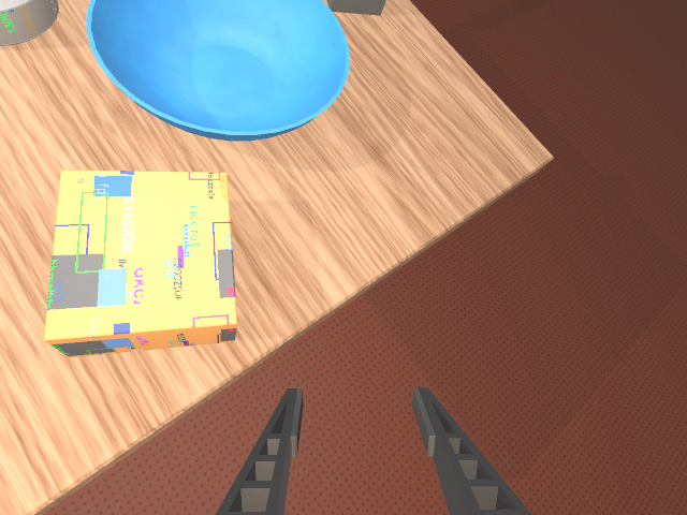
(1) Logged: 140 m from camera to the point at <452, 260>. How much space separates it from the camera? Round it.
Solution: About 138 cm, going by the photo. Is 140 m a typo?
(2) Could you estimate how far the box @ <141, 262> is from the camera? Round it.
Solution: 24 cm.
